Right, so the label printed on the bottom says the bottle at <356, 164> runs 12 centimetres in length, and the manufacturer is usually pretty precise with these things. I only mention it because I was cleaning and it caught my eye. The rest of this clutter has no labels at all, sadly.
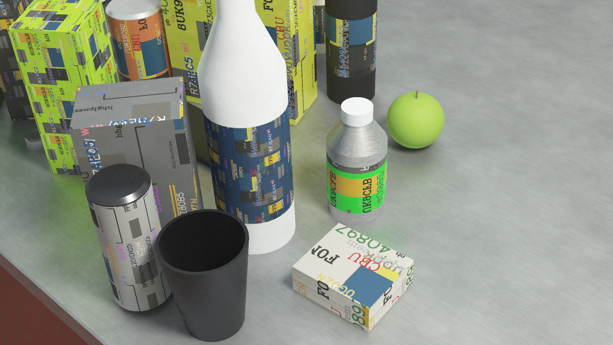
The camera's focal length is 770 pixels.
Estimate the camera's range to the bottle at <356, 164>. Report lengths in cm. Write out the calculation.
True span = 12.0 cm, as given
Edge pixels: (357, 97), (357, 224)
Span in pixels = 224 - 97 = 127 px
Depth = focal length × true span / span in pixels = 770 × 12.0 / 127 = 72.8 cm
